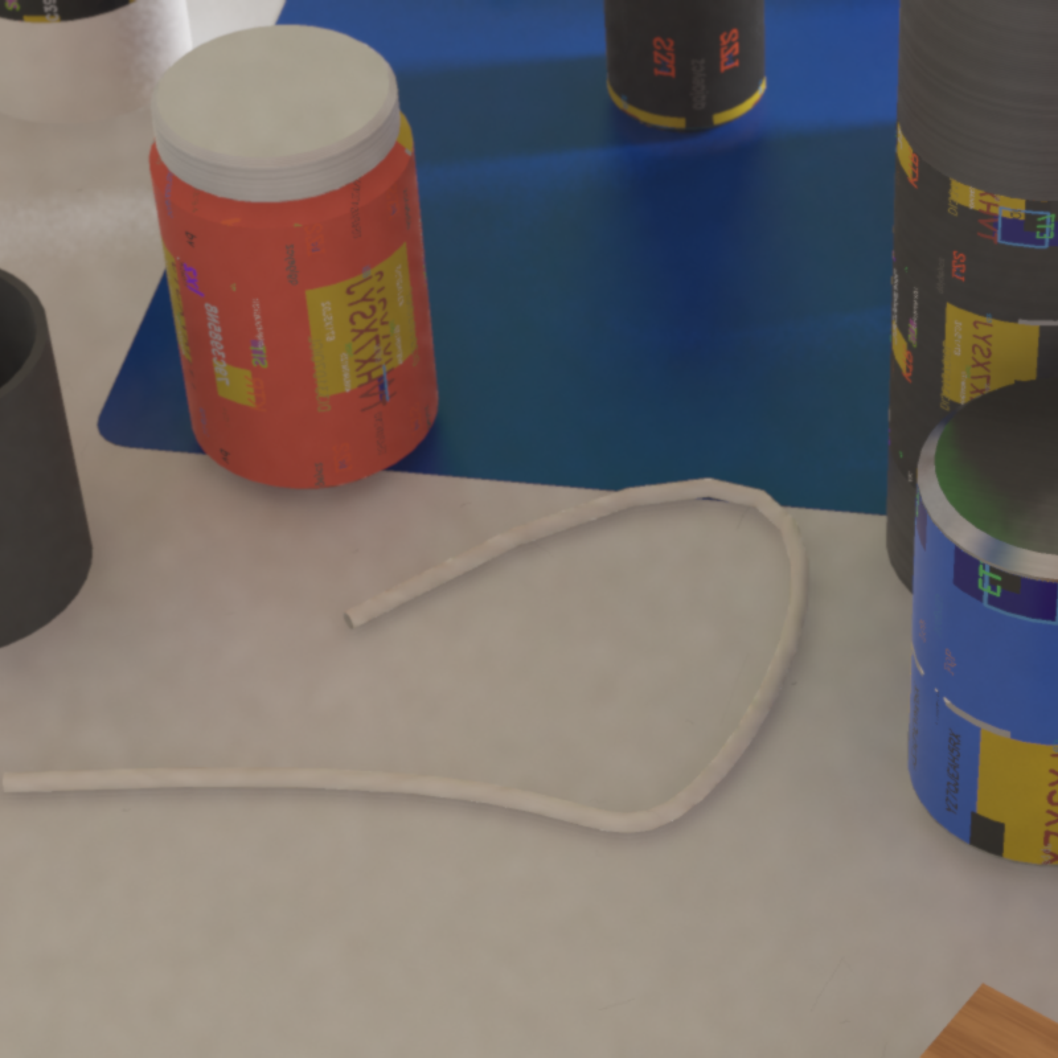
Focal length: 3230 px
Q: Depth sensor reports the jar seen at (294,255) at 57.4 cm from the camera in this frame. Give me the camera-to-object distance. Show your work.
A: Distance = 57.4 cm (given)
No estimate is needed, so the answer is 57.4 cm.
